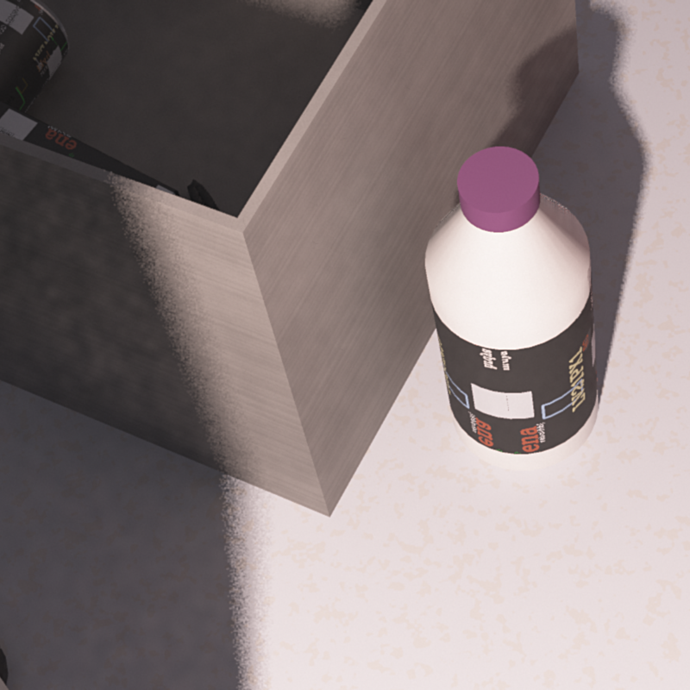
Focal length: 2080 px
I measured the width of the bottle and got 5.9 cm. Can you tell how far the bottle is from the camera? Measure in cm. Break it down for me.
Actual span = 5.9 cm (your figure)
Opposite edges: (435, 321), (592, 295)
Apparent span = √((592 − 435)² + (321 − 295)²) = 159 px
Depth = focal length × actual span / apparent span = 2080 × 5.9 / 159 = 77.2 cm
